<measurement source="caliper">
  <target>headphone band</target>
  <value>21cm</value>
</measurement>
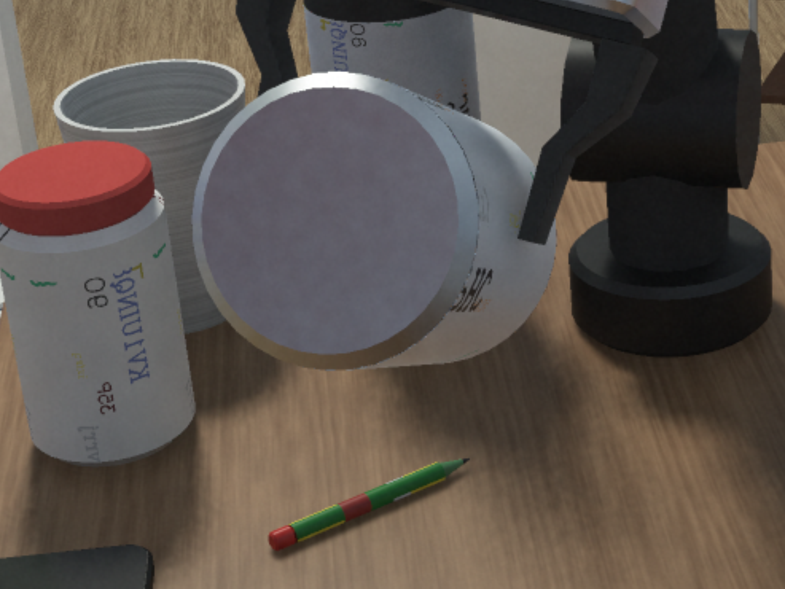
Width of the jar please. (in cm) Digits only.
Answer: 6.9
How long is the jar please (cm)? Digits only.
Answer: 13.6
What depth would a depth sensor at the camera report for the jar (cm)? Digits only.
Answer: 83.9
